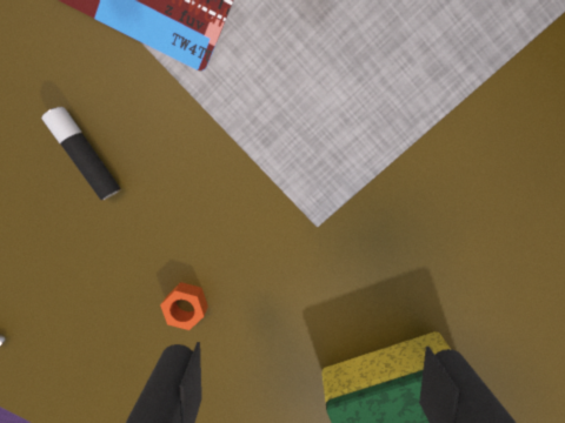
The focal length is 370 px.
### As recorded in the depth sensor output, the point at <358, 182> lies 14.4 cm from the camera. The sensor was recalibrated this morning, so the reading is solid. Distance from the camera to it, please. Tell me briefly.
14.4 cm from the camera.

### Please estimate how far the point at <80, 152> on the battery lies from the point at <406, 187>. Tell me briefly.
12.5 cm

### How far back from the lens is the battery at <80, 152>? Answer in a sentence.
The depth is 13.7 cm.

